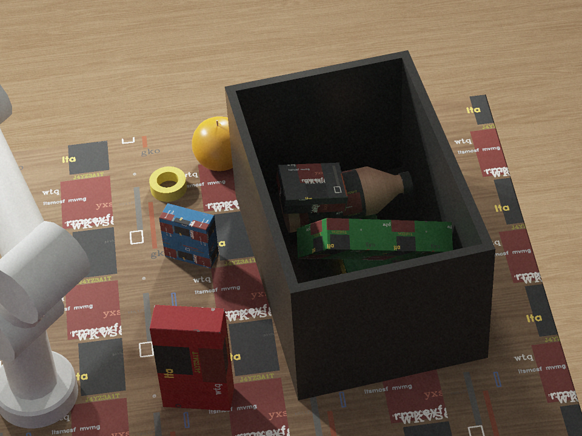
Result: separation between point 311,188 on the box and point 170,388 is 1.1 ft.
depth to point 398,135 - 7.9 ft
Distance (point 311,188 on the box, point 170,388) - 1.1 ft
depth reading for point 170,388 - 7.1 ft
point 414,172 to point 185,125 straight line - 4.9 ft
